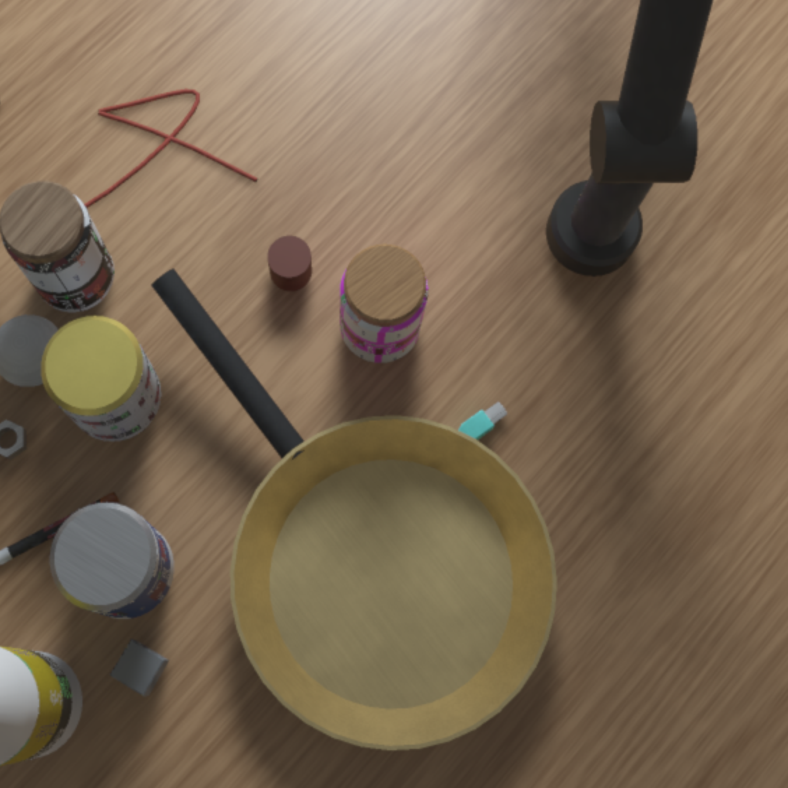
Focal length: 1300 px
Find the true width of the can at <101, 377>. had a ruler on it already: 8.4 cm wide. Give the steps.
Physical size = 8.4 cm (given)
No estimate is needed, so the answer is 8.4 cm.
